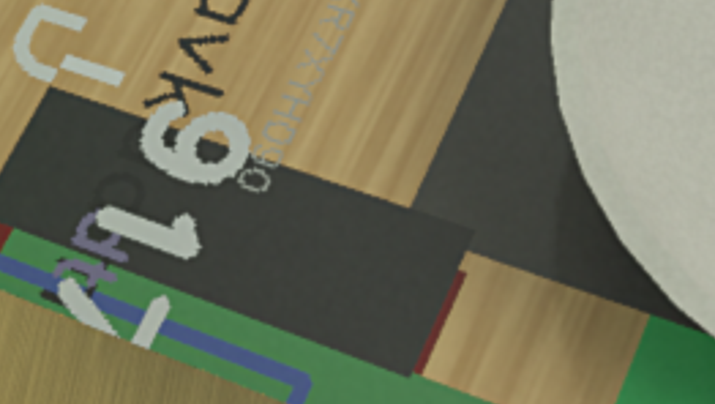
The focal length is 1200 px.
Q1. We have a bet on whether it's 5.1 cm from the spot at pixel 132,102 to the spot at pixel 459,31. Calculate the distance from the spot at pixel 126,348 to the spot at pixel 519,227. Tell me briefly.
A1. Just about 5.4 cm.

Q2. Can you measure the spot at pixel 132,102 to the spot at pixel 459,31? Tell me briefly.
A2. Just about 4.8 cm.

